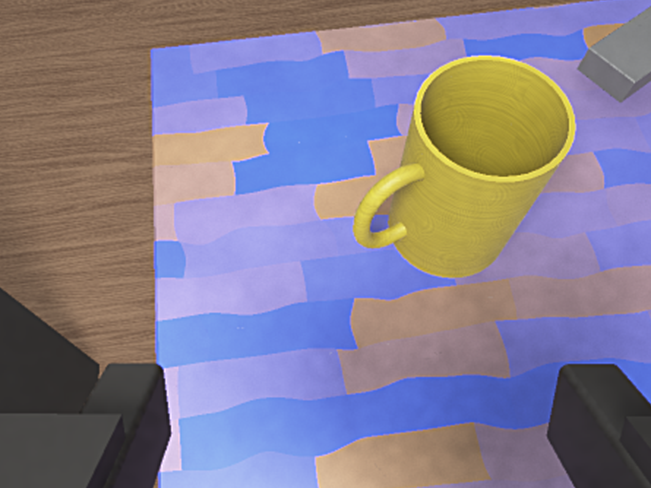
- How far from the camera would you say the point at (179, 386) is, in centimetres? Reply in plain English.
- The point at (179, 386) has a depth from the camera of 34.1 cm.
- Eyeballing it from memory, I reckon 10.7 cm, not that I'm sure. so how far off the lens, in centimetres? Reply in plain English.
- The camera depth at the point at (179, 386) is 34.1 cm.
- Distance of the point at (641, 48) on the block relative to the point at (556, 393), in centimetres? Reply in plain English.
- A straight line from the point at (641, 48) on the block to the point at (556, 393) would be 39.6 cm long.
